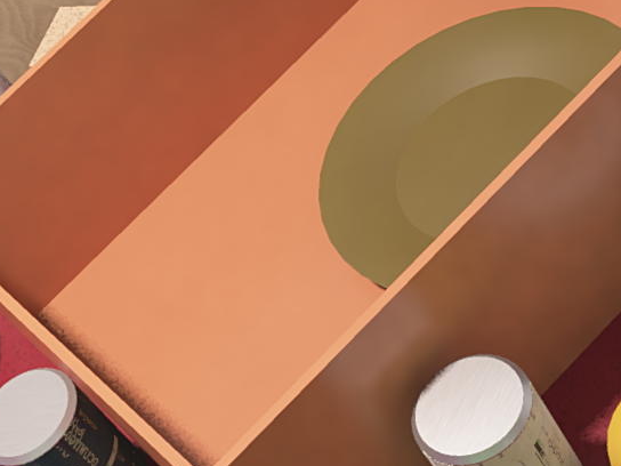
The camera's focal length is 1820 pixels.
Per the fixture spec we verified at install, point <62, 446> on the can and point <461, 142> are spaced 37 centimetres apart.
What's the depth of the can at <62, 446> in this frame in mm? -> Roughly 1187 millimeters.
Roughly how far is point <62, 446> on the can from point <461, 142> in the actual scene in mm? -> 370 millimeters.
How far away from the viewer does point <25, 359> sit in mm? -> Roughly 1398 millimeters.
